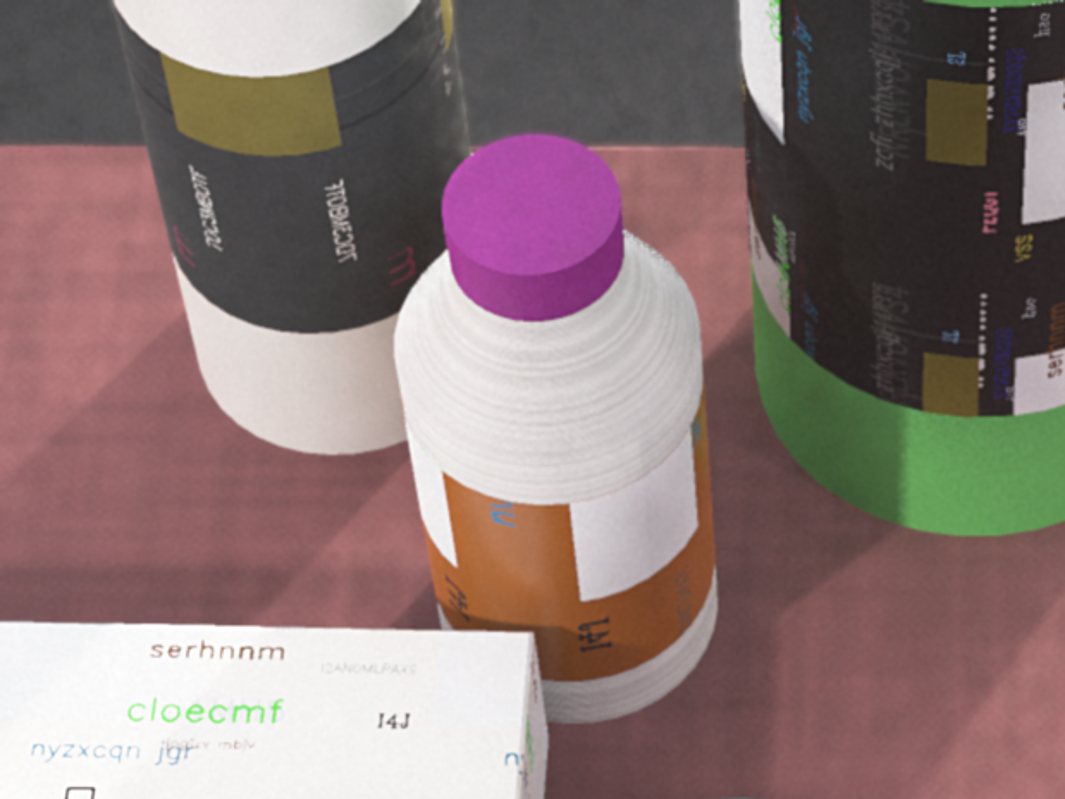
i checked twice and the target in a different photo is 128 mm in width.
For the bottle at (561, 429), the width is 52 mm.
